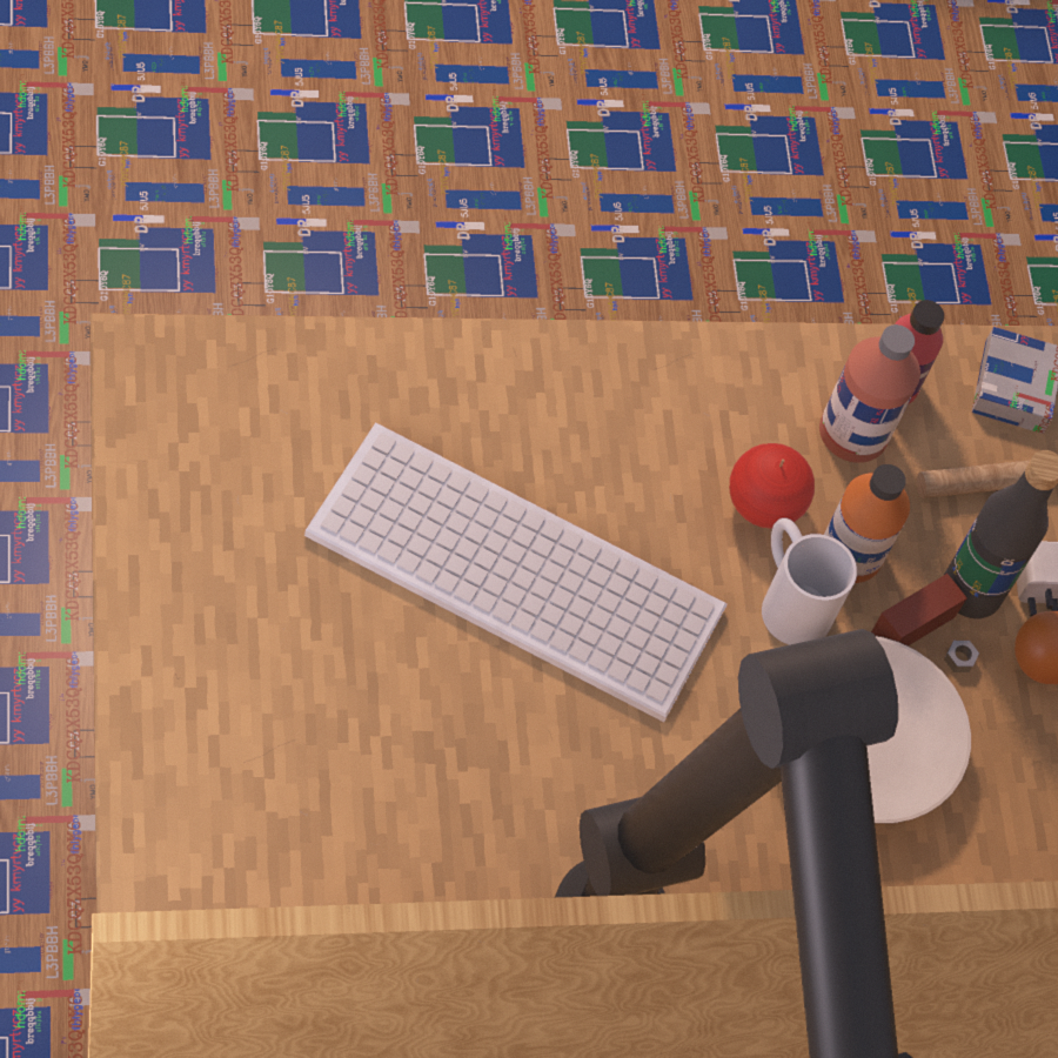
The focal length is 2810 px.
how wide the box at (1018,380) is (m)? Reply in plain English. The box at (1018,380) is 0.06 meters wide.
0.06 meters

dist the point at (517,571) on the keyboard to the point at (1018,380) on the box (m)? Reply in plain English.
0.43 meters

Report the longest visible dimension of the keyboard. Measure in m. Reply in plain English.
It's 0.29 meters long.

